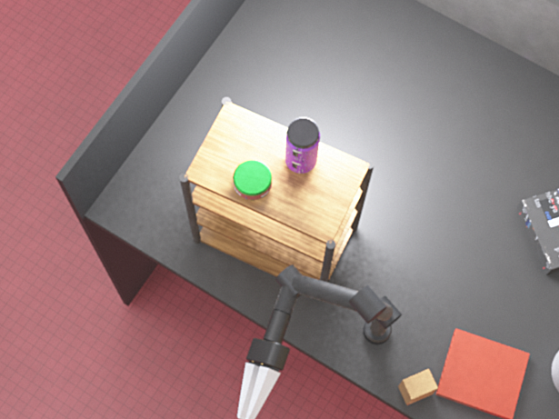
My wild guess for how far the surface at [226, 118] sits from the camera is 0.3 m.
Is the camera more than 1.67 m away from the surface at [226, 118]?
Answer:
Yes.
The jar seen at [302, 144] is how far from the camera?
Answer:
1.97 m.
